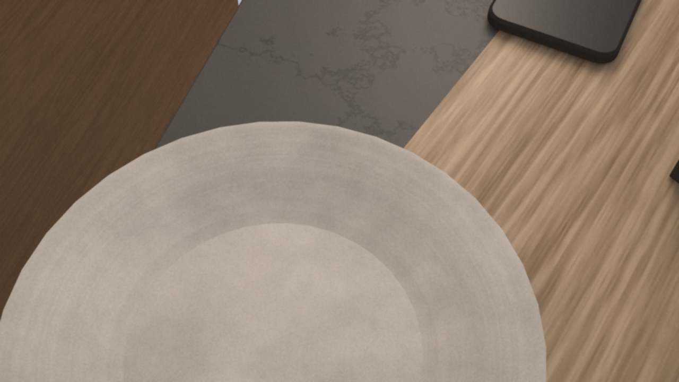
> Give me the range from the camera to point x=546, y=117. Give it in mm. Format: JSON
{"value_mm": 409}
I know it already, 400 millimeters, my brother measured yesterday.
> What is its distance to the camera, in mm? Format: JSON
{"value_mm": 400}
